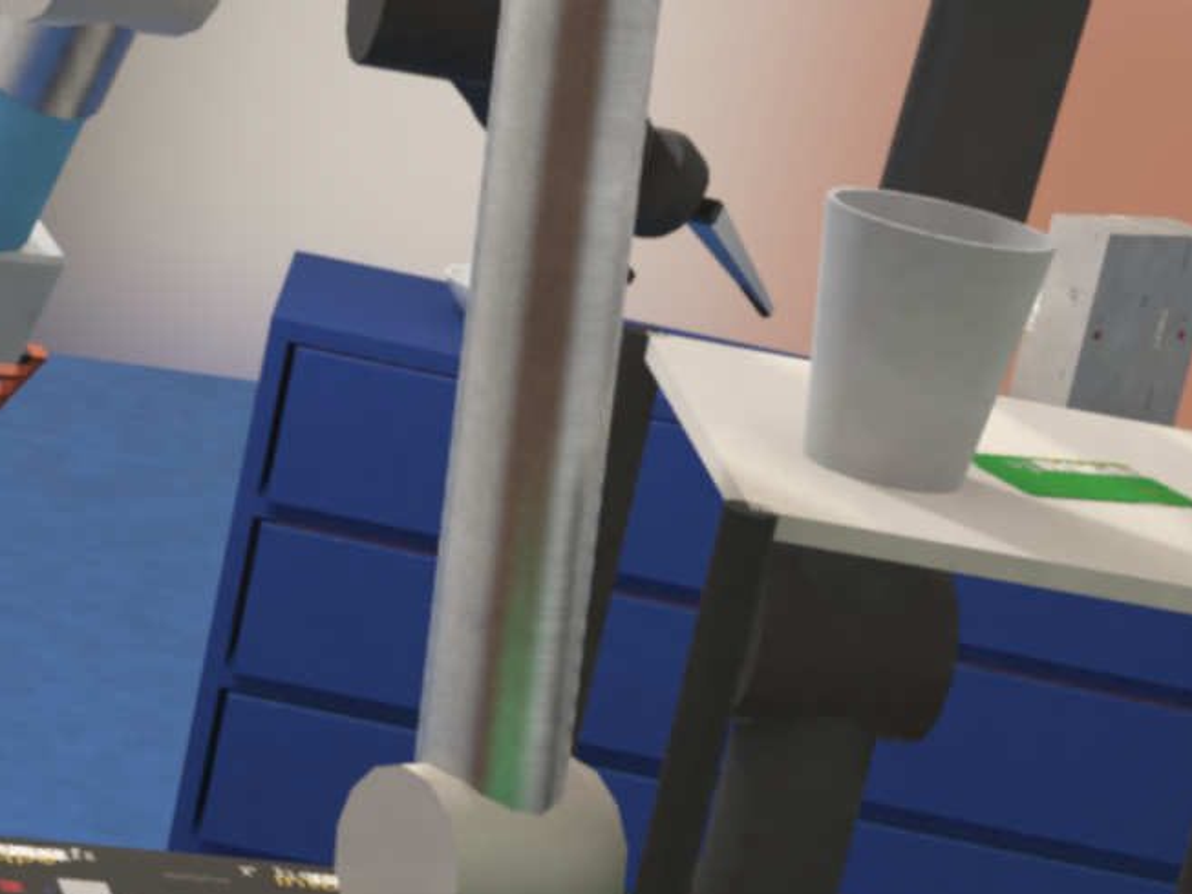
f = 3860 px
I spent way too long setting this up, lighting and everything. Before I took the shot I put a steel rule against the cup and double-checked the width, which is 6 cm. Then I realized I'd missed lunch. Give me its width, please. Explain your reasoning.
True size ≈ 6.0 cm (as stated)
So the width is 6.0 cm.
